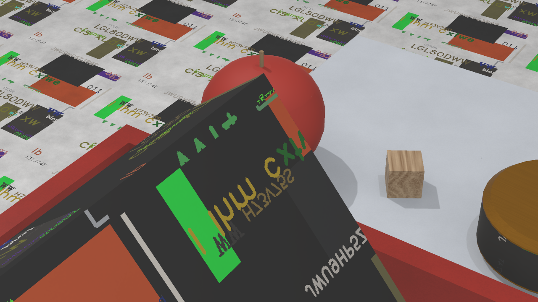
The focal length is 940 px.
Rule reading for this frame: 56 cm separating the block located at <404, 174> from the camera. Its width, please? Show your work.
Distance = 56.0 cm (as stated)
Edges: (385, 173), (423, 174)
Size in pixels = √((423 − 385)² + (174 − 173)²) = 38 px
Actual size = distance × size in pixels / focal length = 56.0 × 38 / 940 = 2.3 cm
